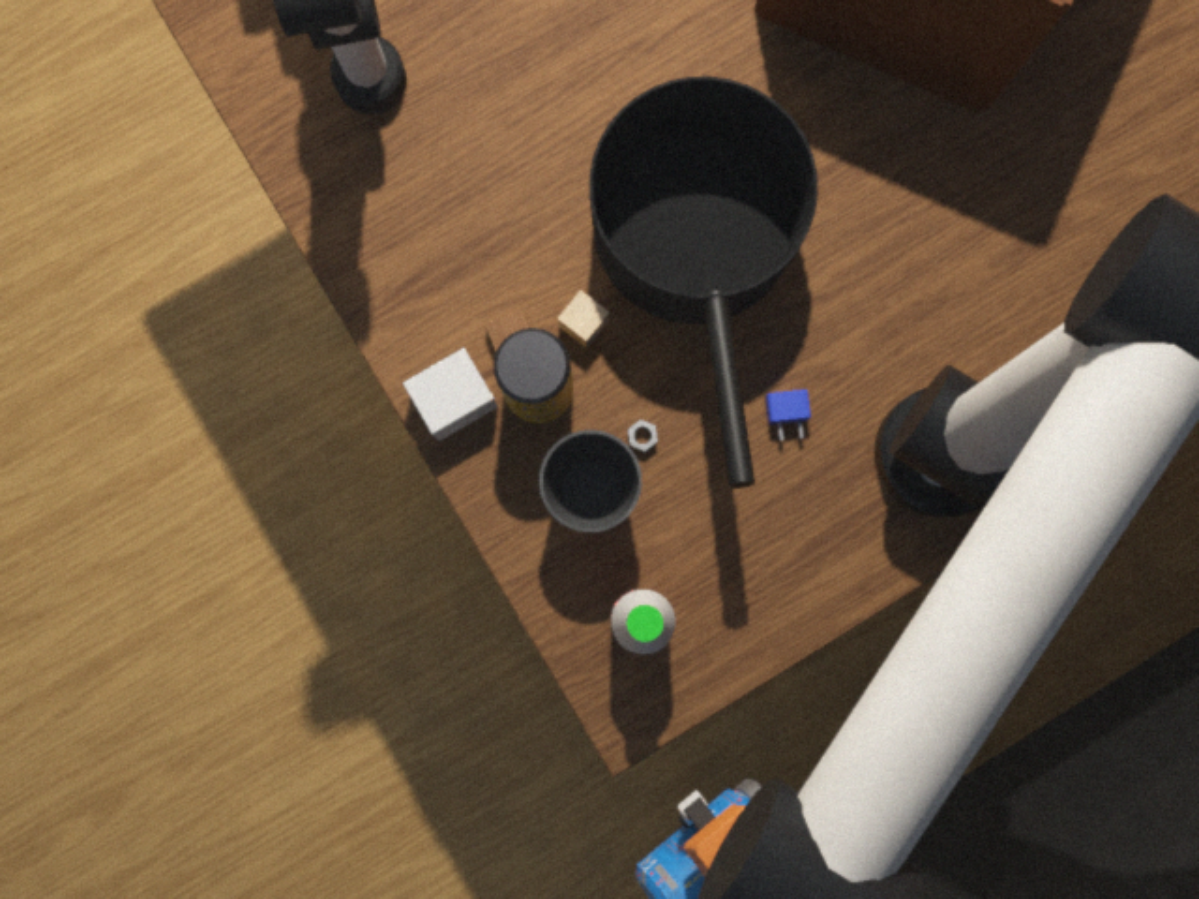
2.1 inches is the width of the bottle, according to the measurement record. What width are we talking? 2.1 inches
